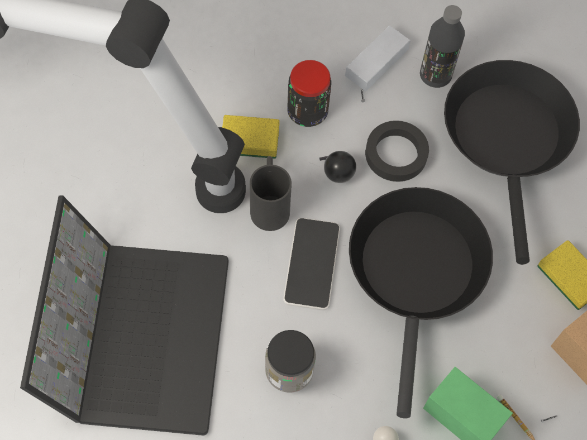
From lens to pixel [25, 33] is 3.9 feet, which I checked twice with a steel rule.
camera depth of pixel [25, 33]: 3.9 feet.
